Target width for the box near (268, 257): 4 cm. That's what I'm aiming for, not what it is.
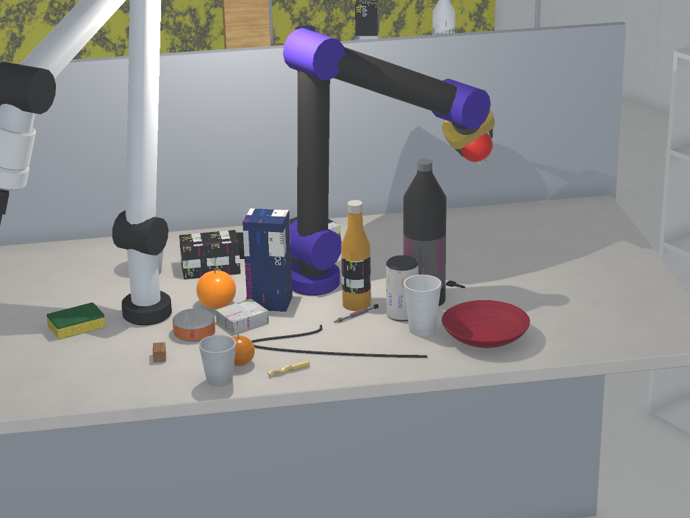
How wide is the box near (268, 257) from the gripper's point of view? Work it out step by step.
Depth ≈ 318.4 cm
Endpoints: (244, 260), (290, 259)
Apparent span = sqrt((290 - 244)^2 + (260 - 259)^2) = 46 px
Focal length ≈ 1550 px
Actual span = depth * apparent span / focal length = 318.4 * 46 / 1550 = 9.4 cm
